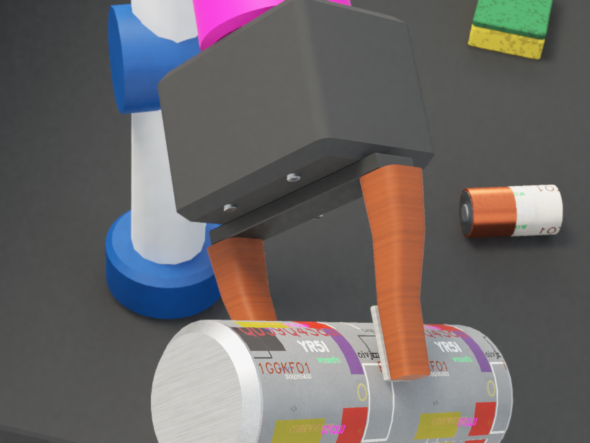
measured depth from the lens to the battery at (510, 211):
89 cm
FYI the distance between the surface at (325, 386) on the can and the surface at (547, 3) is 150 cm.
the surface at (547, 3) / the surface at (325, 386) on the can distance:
150 cm
